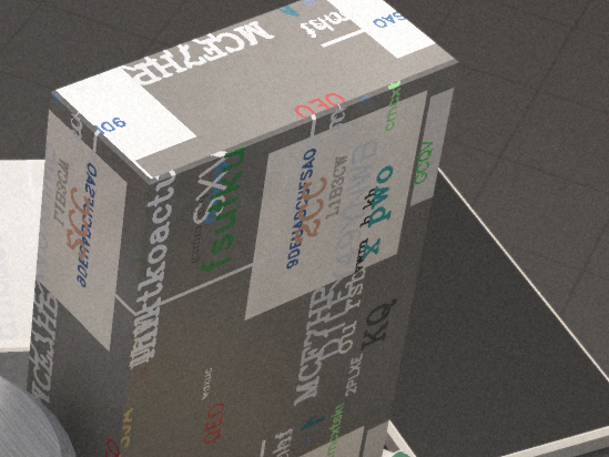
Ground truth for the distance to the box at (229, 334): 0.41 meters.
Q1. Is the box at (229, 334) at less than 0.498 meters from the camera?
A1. Yes

